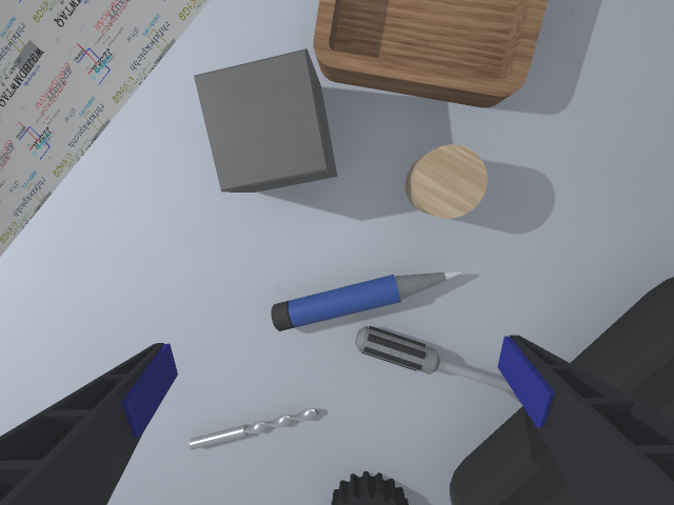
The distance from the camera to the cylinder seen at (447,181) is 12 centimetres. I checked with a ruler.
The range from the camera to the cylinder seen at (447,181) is 12 centimetres.
